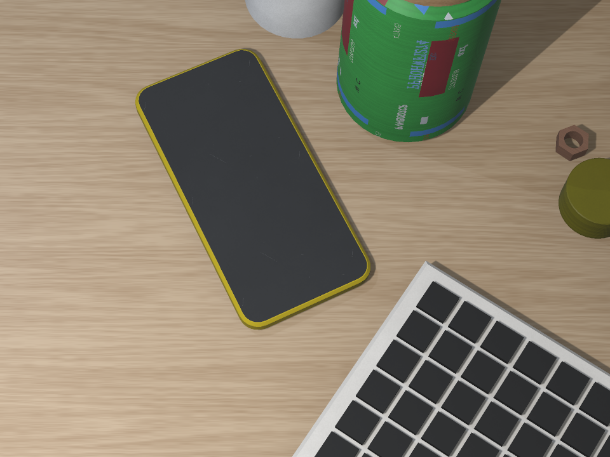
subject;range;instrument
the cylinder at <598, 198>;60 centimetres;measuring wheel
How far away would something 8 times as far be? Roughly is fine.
480 centimetres
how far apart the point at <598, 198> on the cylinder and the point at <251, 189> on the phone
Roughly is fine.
16 centimetres
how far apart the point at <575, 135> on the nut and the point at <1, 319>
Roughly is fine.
29 centimetres
